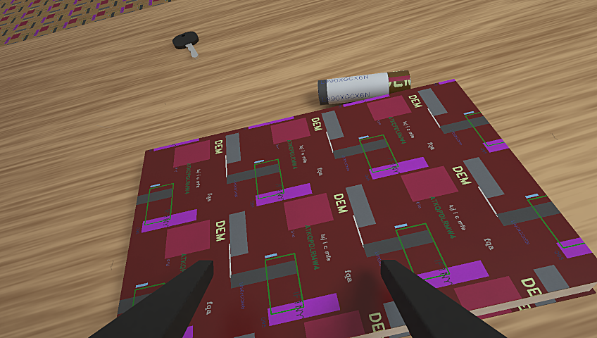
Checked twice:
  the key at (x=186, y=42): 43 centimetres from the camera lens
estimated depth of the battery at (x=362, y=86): 30.2 centimetres
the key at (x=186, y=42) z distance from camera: 43 centimetres
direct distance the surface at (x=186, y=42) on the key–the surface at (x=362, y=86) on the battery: 23.6 centimetres
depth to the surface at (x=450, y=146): 24.4 centimetres
